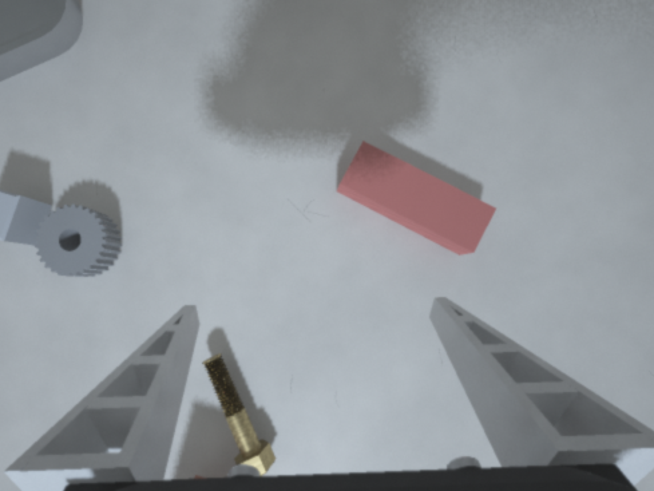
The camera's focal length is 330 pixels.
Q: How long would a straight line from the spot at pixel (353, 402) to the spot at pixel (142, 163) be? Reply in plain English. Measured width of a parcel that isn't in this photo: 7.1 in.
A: Just about 7.6 in.
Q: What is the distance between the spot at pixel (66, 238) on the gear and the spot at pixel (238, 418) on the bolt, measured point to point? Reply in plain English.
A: About 5.6 in.
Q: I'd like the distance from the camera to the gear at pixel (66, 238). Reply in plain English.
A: About 6.8 in.
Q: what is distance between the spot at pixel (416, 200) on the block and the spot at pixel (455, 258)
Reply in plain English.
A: Roughly 1.8 in in a straight line.
